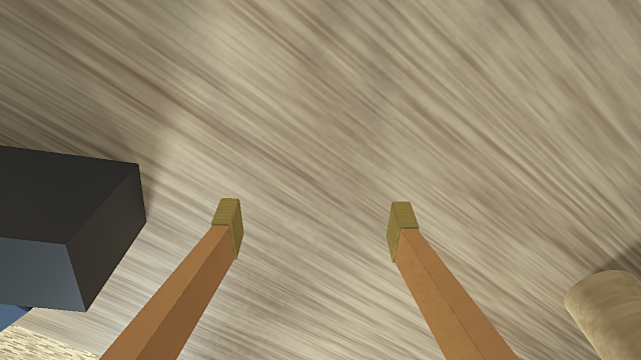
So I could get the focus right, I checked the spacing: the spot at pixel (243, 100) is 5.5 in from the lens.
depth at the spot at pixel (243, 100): 5.5 in.
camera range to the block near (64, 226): 4.6 in.
